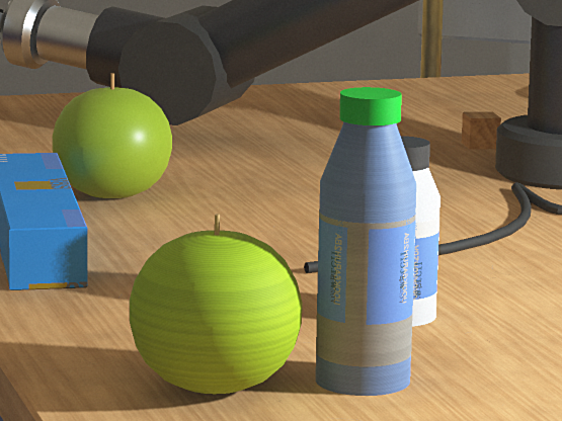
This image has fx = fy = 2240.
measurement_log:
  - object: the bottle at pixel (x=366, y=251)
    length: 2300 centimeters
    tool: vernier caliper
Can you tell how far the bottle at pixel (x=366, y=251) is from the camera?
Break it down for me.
2300 centimeters can't be right, so I'll go by the picture.
Physical span ≈ 15.1 cm
Opposite edges: (362, 395), (371, 87)
Apparent span = √((371 − 362)² + (395 − 87)²) = 308 px
Distance from the camera = focal length × physical span ÷ apparent span = 2240 × 15.1 ÷ 308 = 109.8 cm
